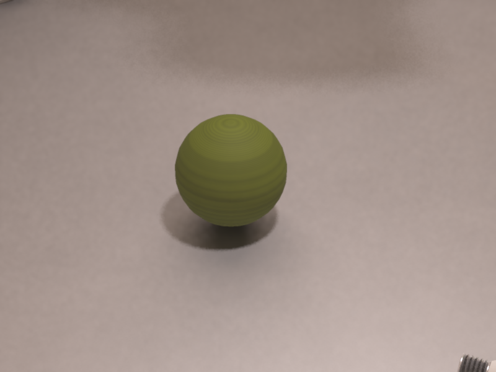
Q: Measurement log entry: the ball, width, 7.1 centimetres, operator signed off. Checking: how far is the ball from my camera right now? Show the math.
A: Real size = 7.1 cm (as stated)
Edge pixels: (175, 170), (286, 170)
Apparent size = 286 − 175 = 111 px
Focal length ≈ 1000 px
Distance = focal length × real size / apparent size = 1000 × 7.1 / 111 = 64.0 cm
